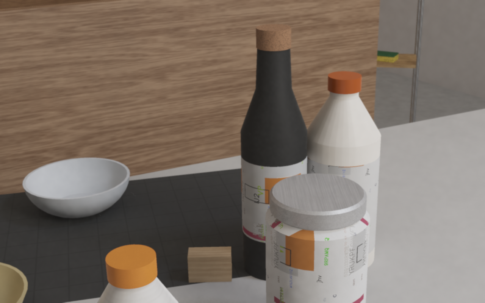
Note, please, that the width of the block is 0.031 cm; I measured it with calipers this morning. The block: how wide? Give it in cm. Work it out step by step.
0.031 cm can't be right, so I'll go by the picture.
Depth ≈ 64.6 cm
Opposite edges: (188, 265), (231, 264)
Span in the image = sqrt((231 - 188)^2 + (265 - 264)^2) = 43 px
Focal length ≈ 700 px
Actual span = depth * span in the image / focal length = 64.6 * 43 / 700 = 4.0 cm
